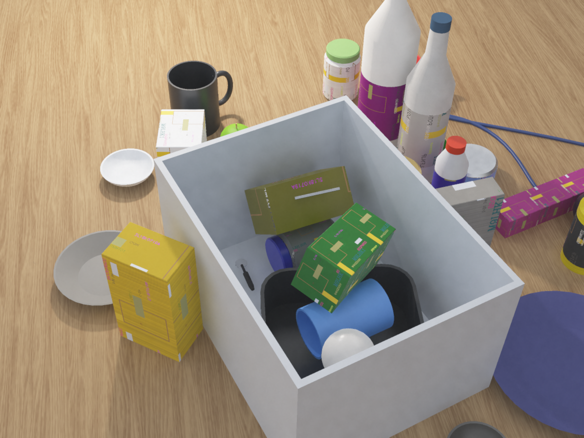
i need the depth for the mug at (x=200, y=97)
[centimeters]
138.1 cm

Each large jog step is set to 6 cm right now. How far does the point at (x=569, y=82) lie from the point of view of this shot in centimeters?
157.6 cm

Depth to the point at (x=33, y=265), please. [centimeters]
123.4 cm

